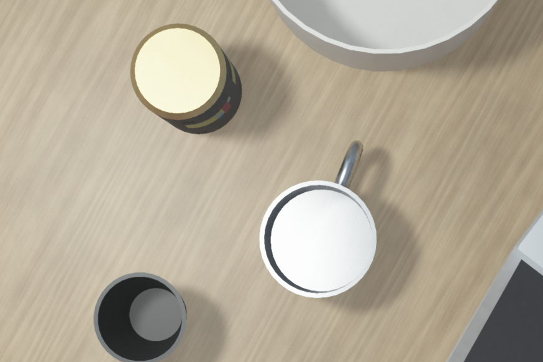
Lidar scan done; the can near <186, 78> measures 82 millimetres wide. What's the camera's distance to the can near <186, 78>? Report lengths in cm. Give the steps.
Physical span ~ 8.2 cm (given)
Edge pixels: (153, 112), (219, 46)
Apparent span = sqrt((219 - 153)**2 + (112 - 46)**2) = 93 px
Focal length ~ 1400 px
Depth = focal length * physical span / apparent span = 1400 * 8.2 / 93 = 123.4 cm
